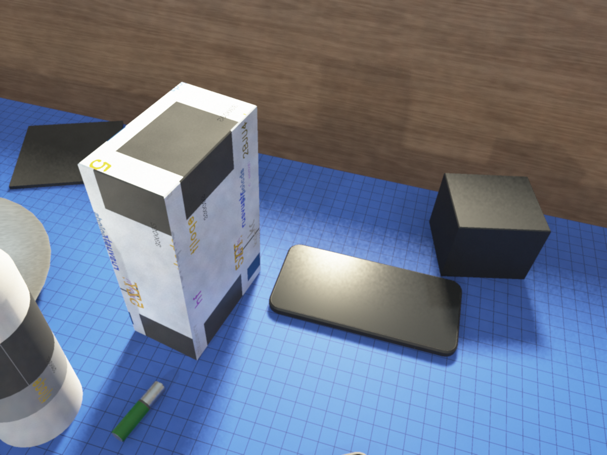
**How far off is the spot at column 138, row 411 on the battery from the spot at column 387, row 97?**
Around 0.5 m, point to point.

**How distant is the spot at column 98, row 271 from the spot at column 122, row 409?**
It's about 0.134 m.

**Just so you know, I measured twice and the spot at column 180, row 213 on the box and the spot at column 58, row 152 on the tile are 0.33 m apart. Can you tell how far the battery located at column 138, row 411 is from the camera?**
Depth: 0.362 m.

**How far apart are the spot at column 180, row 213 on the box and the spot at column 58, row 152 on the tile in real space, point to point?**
It comes to 0.33 m.

